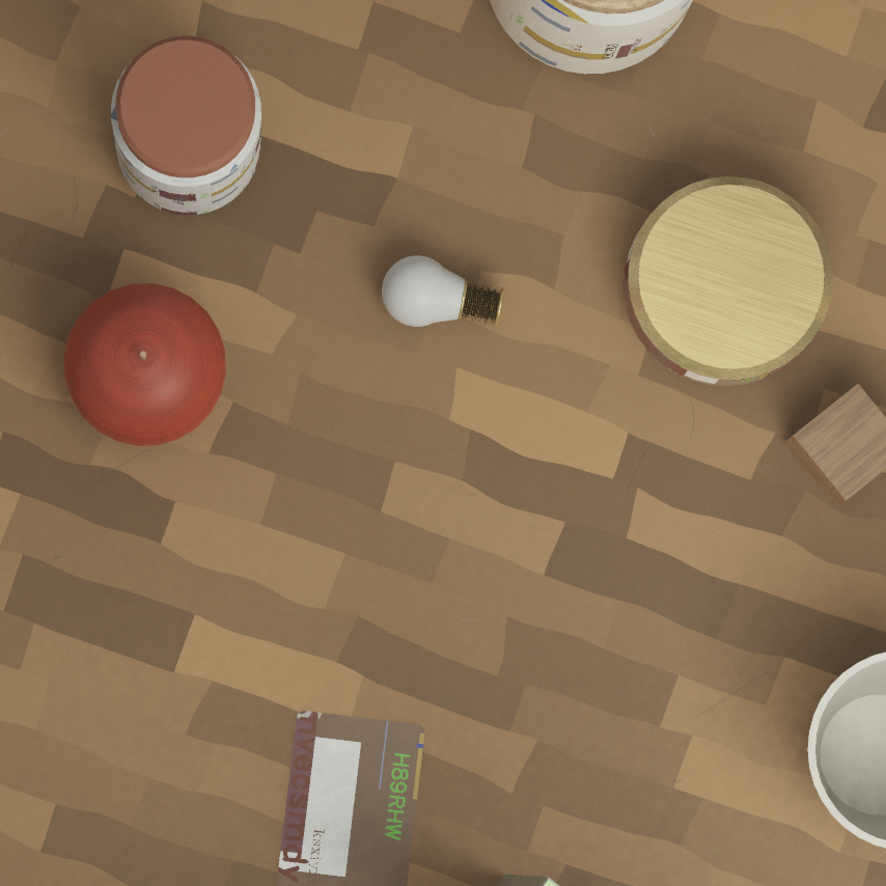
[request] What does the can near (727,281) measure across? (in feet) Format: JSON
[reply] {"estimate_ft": 0.3}
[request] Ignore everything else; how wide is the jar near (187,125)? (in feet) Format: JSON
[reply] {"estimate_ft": 0.2}
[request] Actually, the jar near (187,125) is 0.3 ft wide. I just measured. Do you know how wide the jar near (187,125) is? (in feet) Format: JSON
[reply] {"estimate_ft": 0.3}
